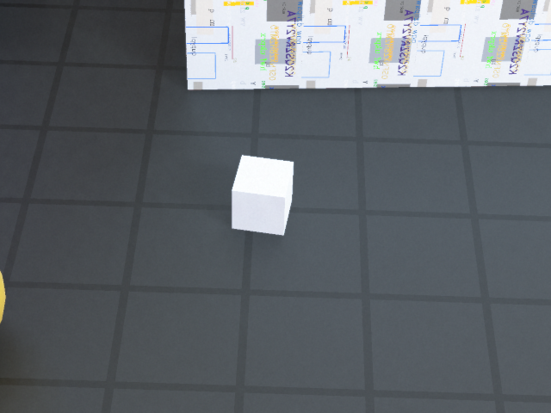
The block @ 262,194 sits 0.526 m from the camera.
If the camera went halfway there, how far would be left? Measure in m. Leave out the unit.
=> 0.263
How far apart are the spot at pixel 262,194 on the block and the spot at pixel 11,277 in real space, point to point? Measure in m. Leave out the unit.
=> 0.115
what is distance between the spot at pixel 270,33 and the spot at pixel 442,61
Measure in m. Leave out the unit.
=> 0.091
